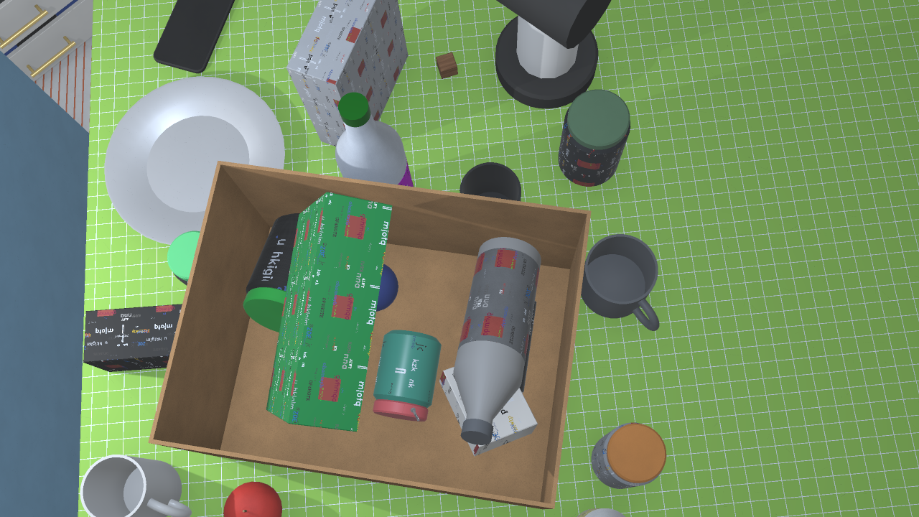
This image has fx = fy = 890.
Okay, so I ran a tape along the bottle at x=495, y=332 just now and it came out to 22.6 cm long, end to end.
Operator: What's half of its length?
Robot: 11.3 cm
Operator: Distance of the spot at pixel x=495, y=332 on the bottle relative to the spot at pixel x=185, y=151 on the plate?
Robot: 55.1 cm
